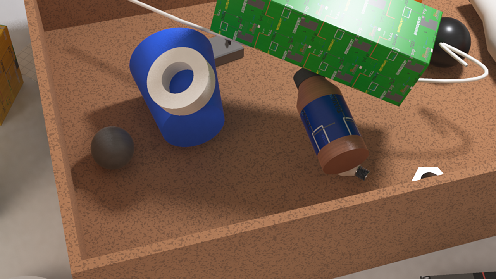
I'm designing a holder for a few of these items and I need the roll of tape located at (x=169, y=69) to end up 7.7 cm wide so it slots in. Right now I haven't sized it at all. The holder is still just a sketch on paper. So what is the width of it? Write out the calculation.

Depth ≈ 69.7 cm
Endpoints: (157, 58), (204, 105)
Size in the image = √((204 − 157)² + (105 − 58)²) = 66 px
Focal length ≈ 750 px
Actual size = depth × size in the image ÷ focal length = 69.7 × 66 ÷ 750 = 6.1 cm
